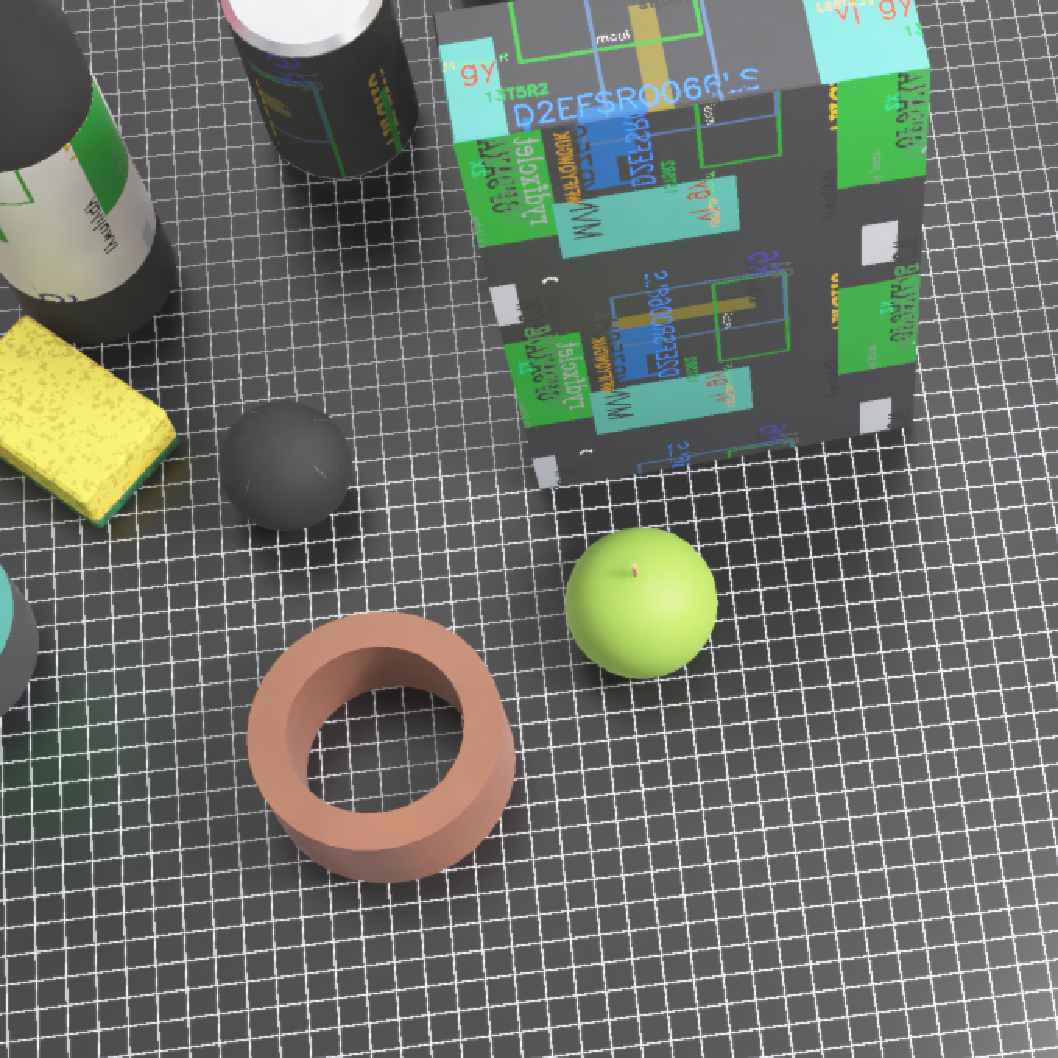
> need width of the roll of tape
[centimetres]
10.7
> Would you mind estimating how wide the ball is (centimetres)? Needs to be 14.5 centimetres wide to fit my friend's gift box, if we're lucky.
5.7
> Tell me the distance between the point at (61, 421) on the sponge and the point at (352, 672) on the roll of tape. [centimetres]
18.4
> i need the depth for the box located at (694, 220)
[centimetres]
104.3
